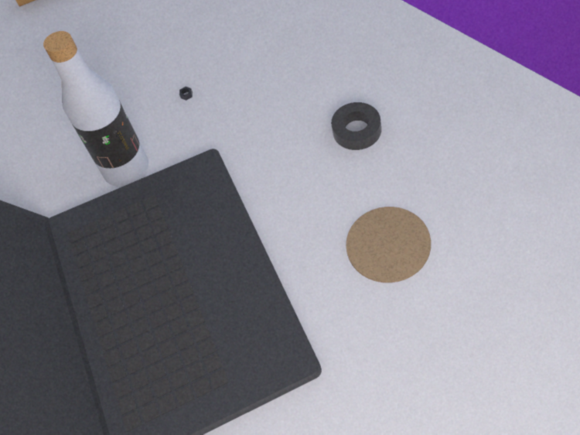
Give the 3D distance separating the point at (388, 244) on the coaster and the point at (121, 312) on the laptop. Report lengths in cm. ~30.8 centimeters
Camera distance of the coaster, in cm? ~92.7 centimeters
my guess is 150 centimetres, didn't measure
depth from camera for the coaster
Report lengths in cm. ~92.7 centimeters
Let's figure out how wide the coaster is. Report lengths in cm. ~9.7 centimeters
